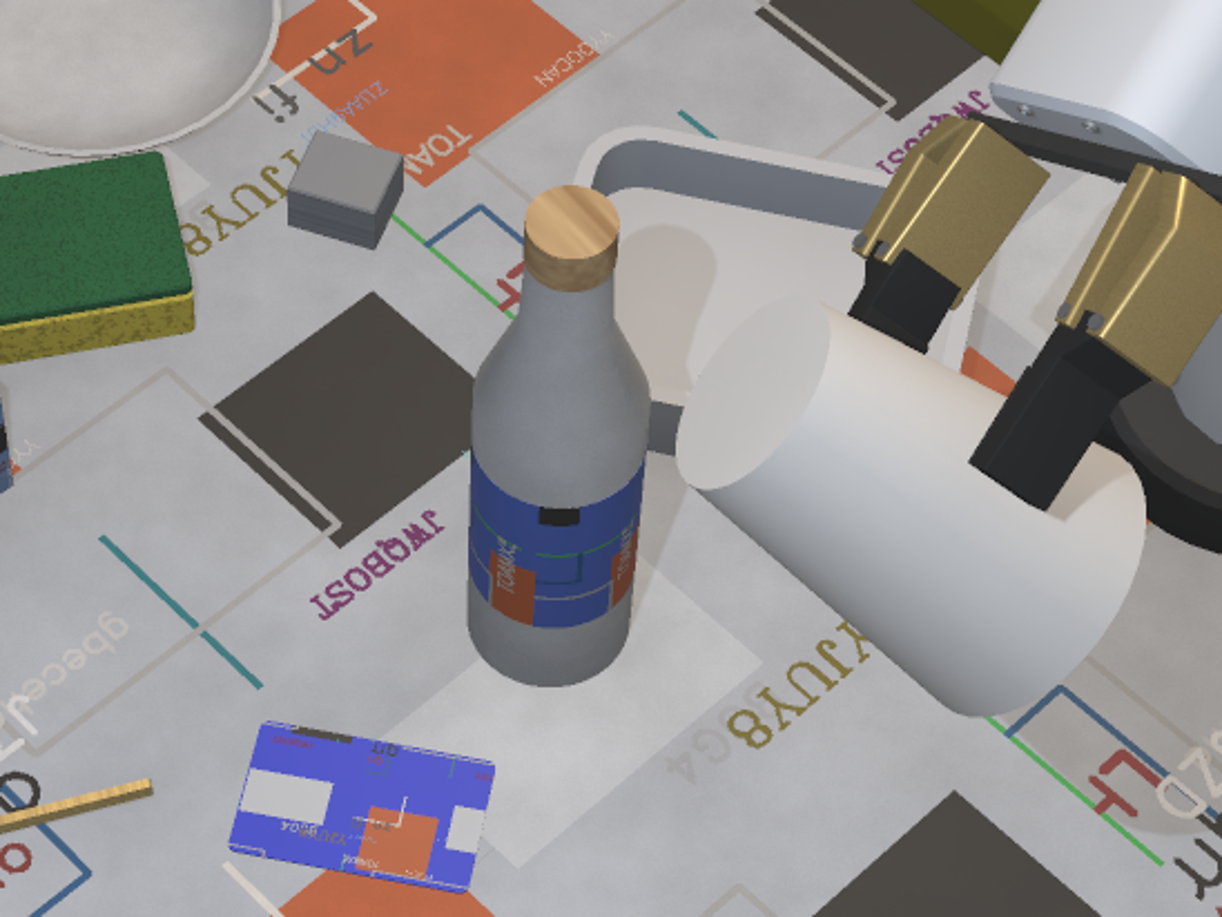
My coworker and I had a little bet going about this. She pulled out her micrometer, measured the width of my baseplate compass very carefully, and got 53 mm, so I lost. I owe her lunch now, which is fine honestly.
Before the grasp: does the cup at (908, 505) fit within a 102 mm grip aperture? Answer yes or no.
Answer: Yes.
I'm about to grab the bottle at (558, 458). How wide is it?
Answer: About 58 mm.
